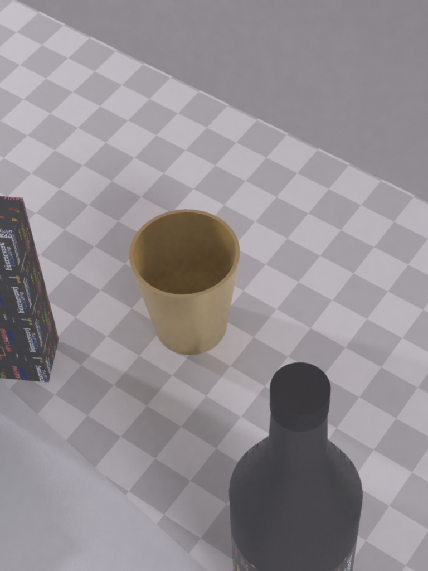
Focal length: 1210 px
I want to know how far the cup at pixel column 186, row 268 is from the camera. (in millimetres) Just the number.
969
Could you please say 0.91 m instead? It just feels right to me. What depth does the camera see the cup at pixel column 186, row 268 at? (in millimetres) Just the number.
969
